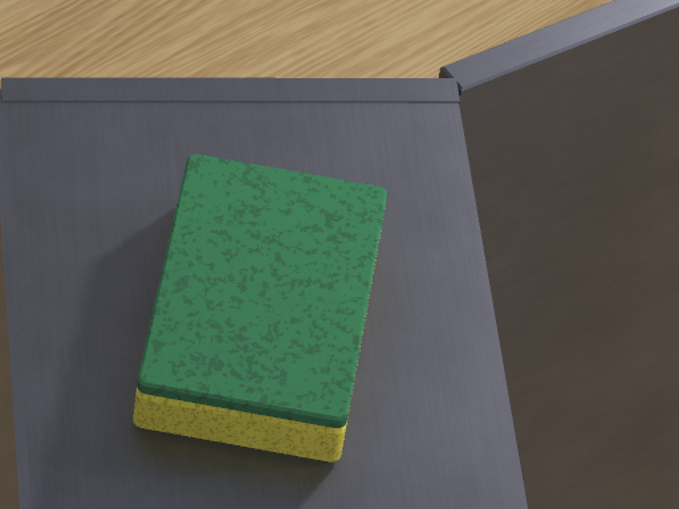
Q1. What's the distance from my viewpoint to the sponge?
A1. 1.42 meters

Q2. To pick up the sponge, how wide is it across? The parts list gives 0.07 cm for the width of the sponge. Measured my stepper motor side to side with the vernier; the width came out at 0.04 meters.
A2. About 0.07 meters, going by the photo. Is 0.07 cm a typo?

